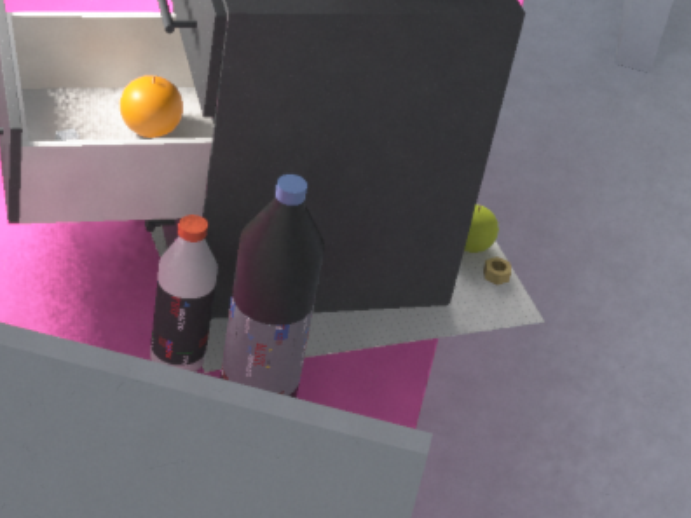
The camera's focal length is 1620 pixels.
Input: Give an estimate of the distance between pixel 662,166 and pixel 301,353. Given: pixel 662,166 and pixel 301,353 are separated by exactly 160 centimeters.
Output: 160 centimeters
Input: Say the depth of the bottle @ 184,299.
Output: 153.3 centimeters
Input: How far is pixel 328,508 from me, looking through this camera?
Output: 98.5 centimeters
